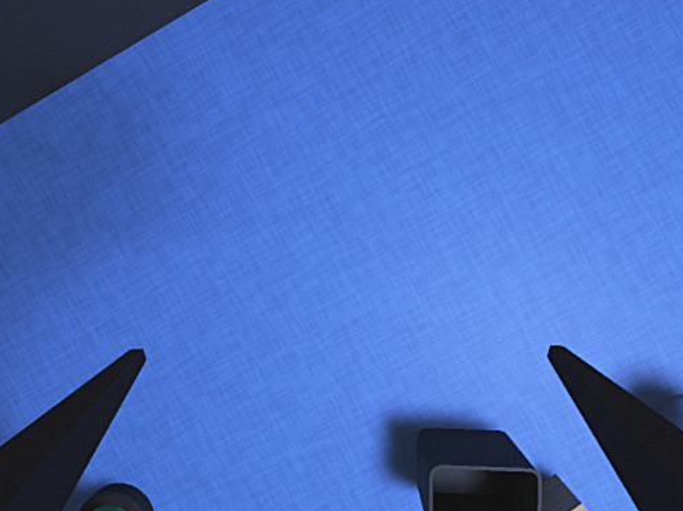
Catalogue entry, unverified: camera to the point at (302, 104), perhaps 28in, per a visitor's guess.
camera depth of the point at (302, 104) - 18in
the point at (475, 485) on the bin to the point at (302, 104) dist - 20in
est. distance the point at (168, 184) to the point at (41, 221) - 7in
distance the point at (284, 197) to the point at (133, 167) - 8in
